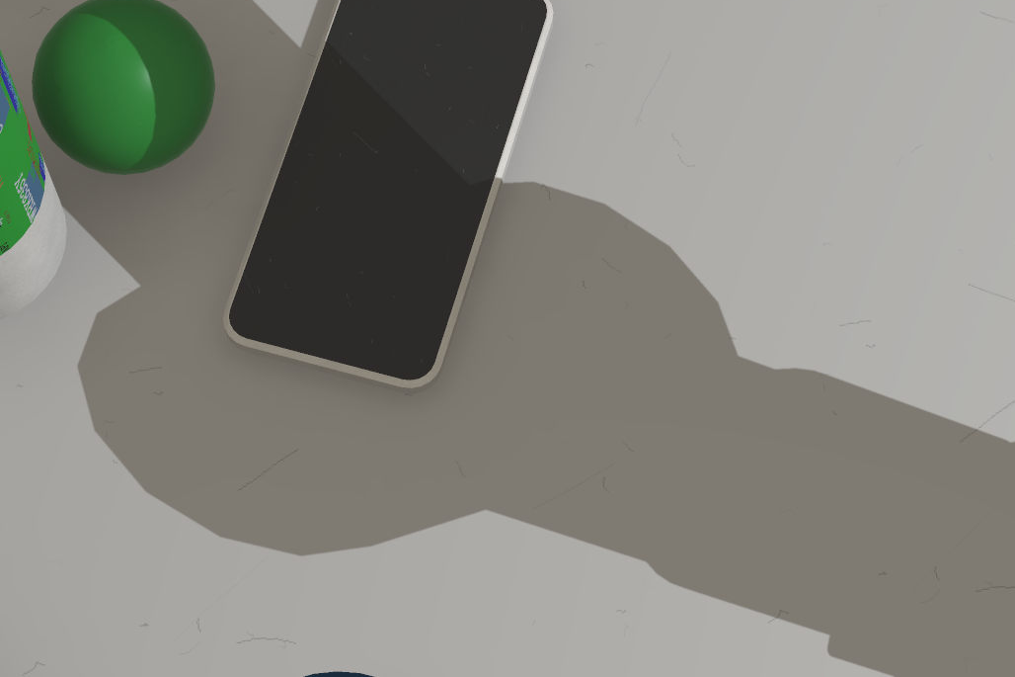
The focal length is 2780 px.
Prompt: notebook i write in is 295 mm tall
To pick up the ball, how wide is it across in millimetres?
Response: 56 mm

